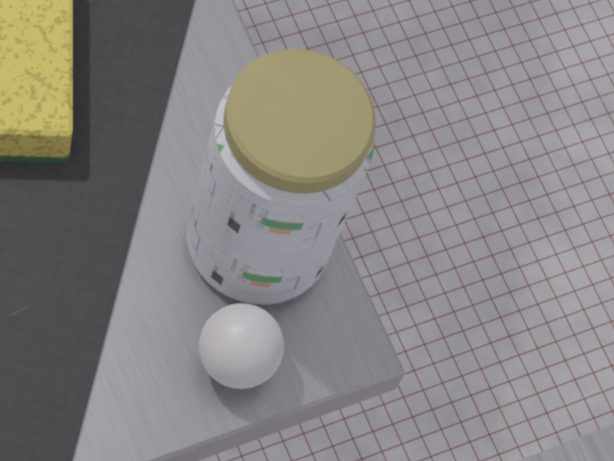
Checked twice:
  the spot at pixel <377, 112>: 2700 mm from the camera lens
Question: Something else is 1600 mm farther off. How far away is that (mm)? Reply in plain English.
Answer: Going by the figure you gave, it's 4300 mm.

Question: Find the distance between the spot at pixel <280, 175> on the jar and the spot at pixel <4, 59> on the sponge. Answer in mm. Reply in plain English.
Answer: The Euclidean distance from the spot at pixel <280, 175> on the jar to the spot at pixel <4, 59> on the sponge measures 266 mm.

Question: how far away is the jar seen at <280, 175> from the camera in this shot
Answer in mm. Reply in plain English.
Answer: Relative to the camera, the jar seen at <280, 175> sits at a depth of 1188 mm.

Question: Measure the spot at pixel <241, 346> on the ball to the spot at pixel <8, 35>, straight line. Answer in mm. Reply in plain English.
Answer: Measured in 3D, the distance from the spot at pixel <241, 346> on the ball to the spot at pixel <8, 35> is 277 mm.

